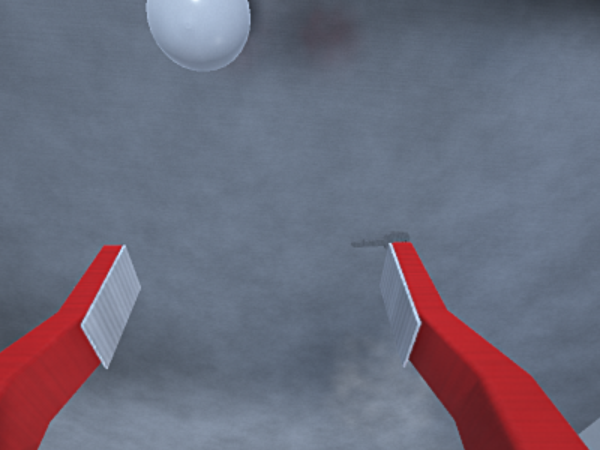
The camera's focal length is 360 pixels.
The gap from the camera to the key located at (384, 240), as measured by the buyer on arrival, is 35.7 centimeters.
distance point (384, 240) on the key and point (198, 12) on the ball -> 25.4 centimeters
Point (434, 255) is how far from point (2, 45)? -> It comes to 40.6 centimeters.
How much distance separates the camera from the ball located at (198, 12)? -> 18.4 centimeters from the camera.
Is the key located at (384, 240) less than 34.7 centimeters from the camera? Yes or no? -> no
